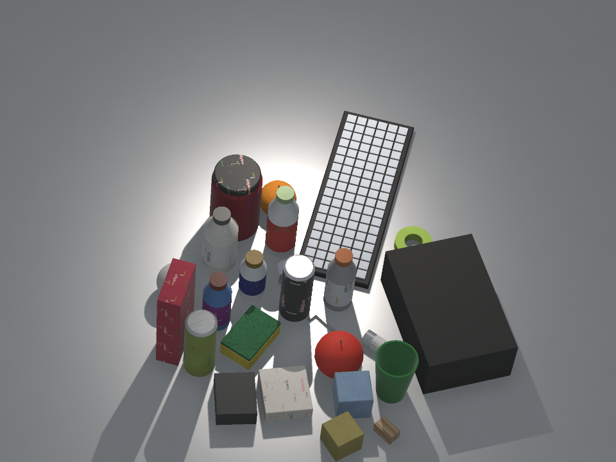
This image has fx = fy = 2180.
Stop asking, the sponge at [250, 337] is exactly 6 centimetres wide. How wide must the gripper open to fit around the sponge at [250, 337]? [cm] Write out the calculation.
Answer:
True span ≈ 6.0 cm (from the question)
No estimate is needed, so the answer is 6.0 cm.
